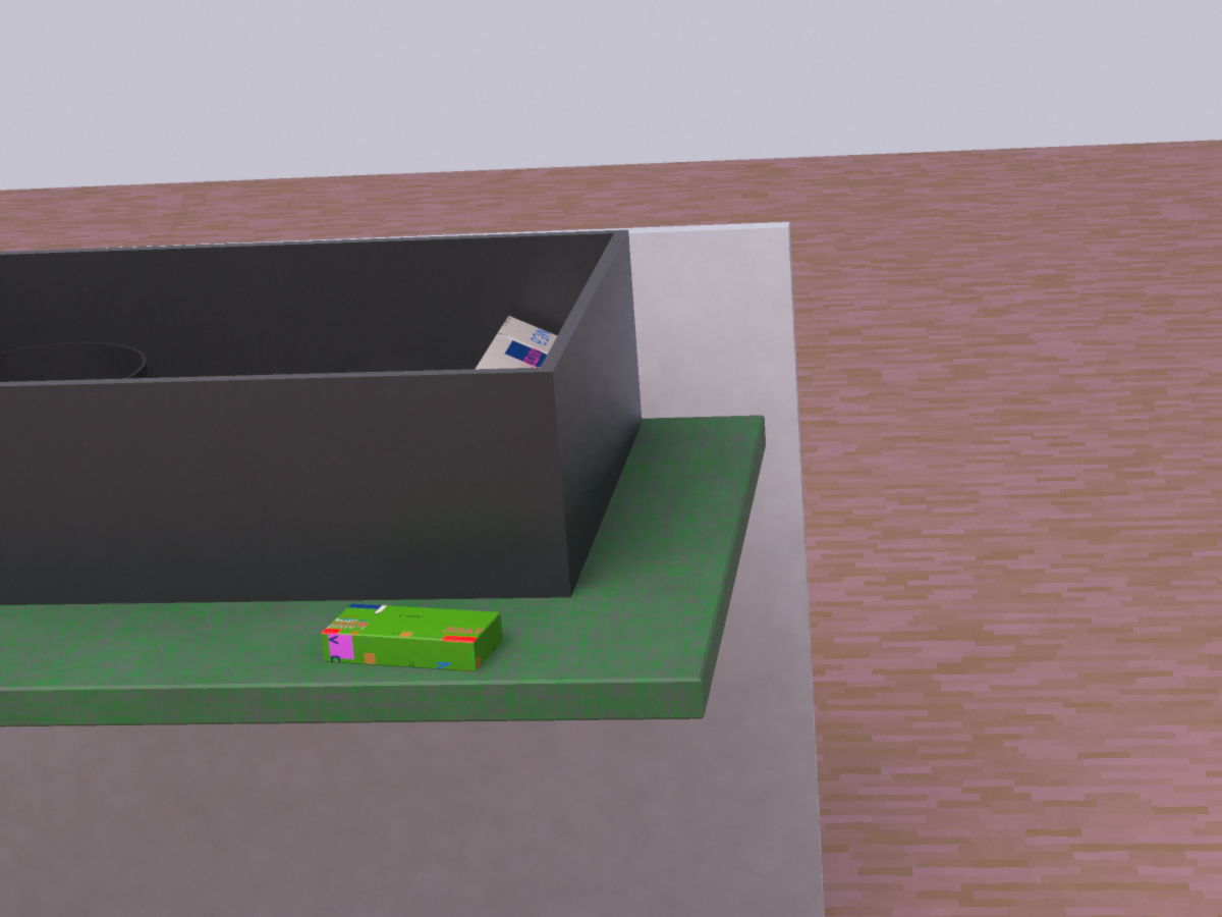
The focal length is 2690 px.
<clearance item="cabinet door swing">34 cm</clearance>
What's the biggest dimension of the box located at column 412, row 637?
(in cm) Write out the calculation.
Distance ≈ 184.1 cm
Edge pixels: (322, 632), (500, 642)
Apparent size = √((500 - 322)² + (642 - 632)²) = 178 px
Actual size = distance × apparent size / focal length = 184.1 × 178 / 2690 = 12.2 cm
